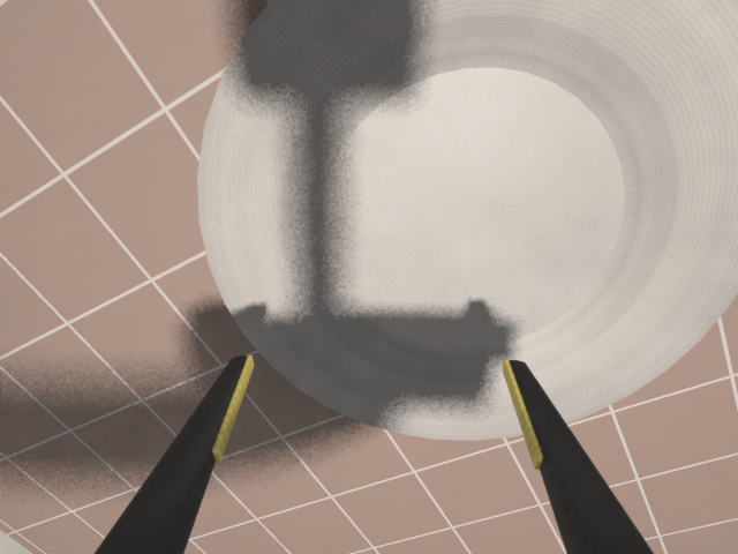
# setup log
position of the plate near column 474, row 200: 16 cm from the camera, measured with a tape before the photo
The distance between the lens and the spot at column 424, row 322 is 19 cm.
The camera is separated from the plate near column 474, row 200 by 16 cm.
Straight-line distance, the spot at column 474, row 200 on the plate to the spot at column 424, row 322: 5 cm.
